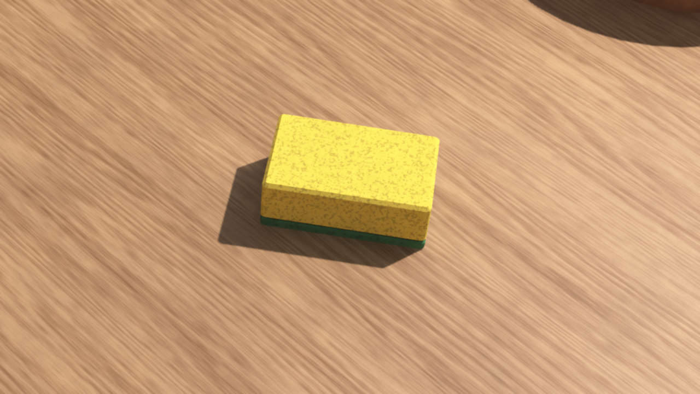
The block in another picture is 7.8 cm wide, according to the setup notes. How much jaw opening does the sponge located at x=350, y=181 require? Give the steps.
Depth ≈ 74.7 cm
Edges: (265, 168), (432, 193)
Apparent size = sqrt((432 - 265)^2 + (193 - 168)^2) = 169 px
Focal length ≈ 1330 px
Actual size = depth * apparent size / focal length = 74.7 * 169 / 1330 = 9.5 cm
